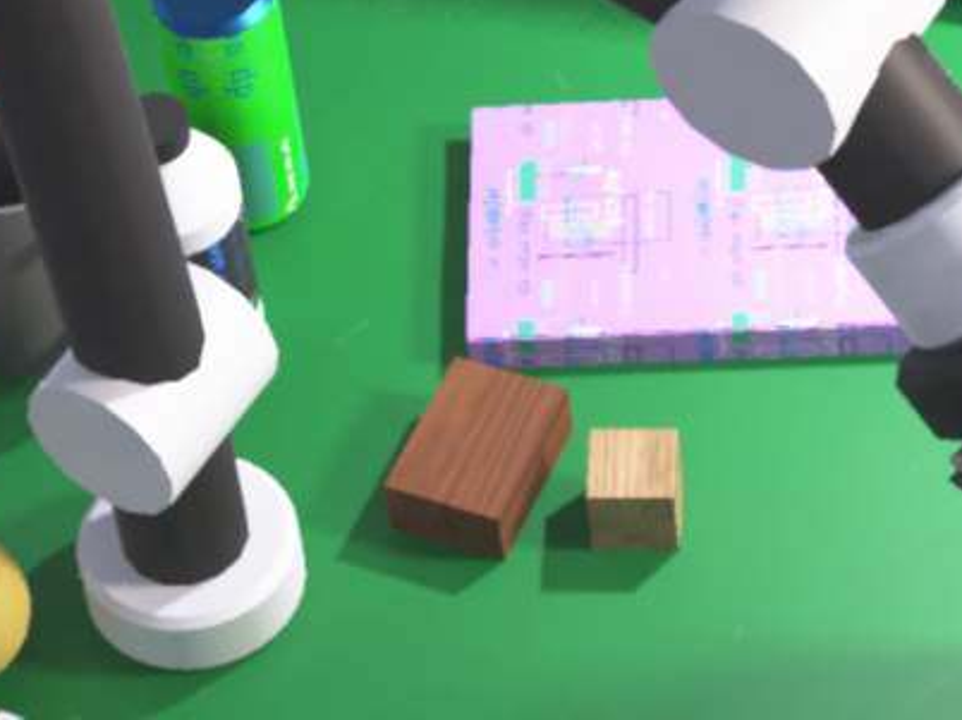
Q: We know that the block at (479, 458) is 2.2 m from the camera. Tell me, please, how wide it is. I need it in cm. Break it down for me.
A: Depth ≈ 220.0 cm, as given
Opposite edges: (418, 425), (539, 489)
Span in the image = sqrt((539 - 418)^2 + (489 - 425)^2) = 137 px
Focal length ≈ 5310 px
True span = depth * span in the image / focal length = 220.0 * 137 / 5310 = 5.7 cm
